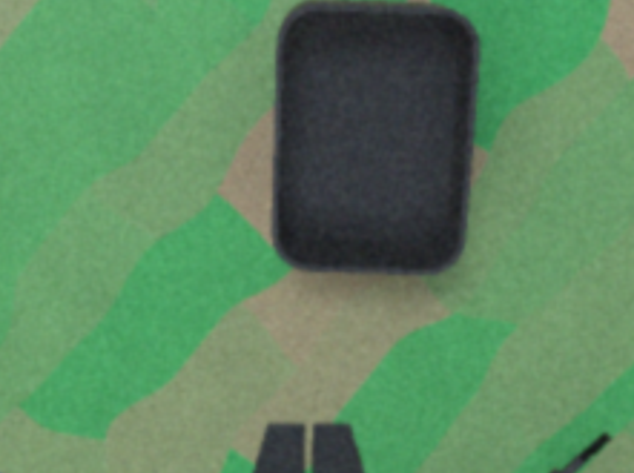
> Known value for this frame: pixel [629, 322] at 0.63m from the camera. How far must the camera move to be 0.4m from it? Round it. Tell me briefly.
That would be 0.23m.
